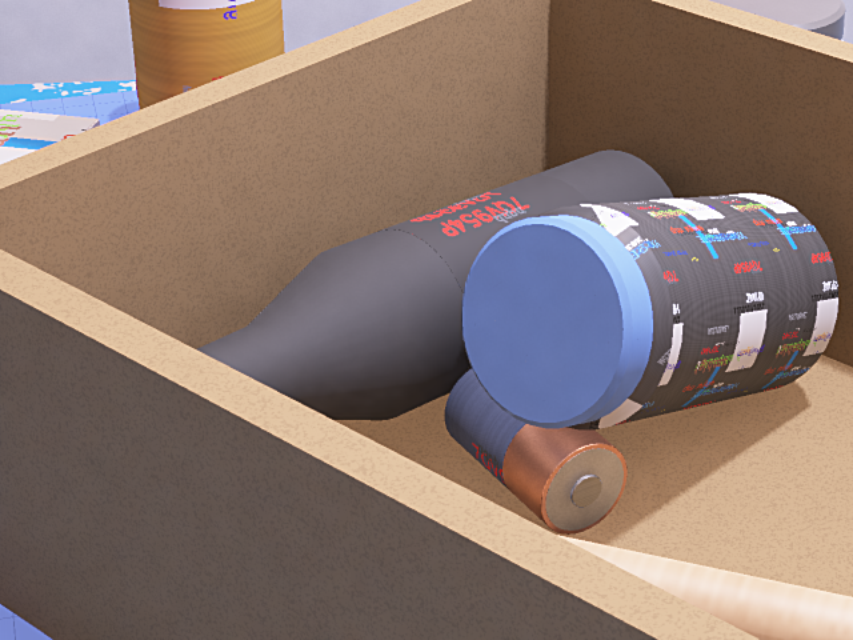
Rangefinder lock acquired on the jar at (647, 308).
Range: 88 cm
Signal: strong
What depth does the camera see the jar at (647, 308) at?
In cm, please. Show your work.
Distance from the camera ≈ 88.0 cm (given)
No estimate is needed, so the answer is 88.0 cm.
